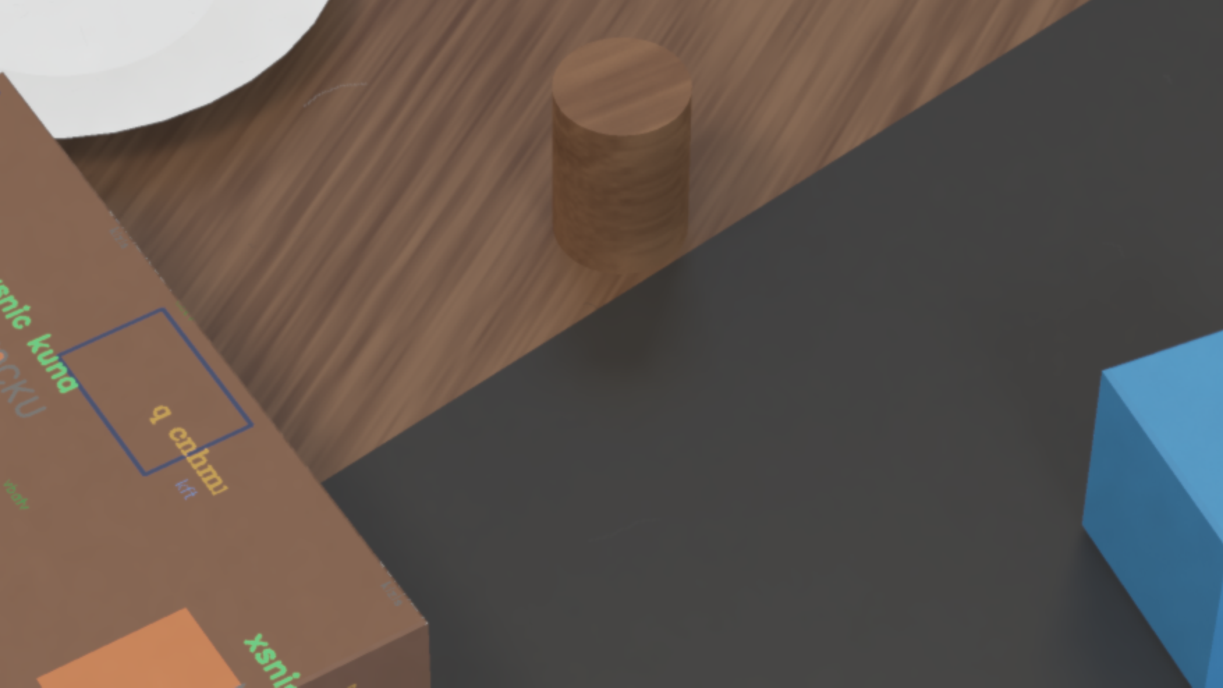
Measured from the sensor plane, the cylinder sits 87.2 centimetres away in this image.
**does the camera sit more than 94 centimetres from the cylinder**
no

